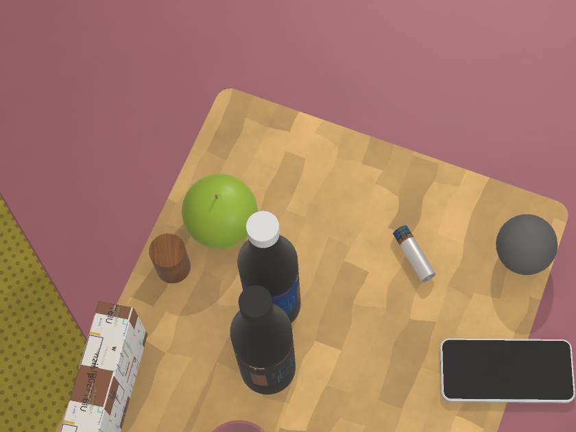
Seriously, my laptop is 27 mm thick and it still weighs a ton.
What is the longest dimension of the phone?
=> roughly 142 mm
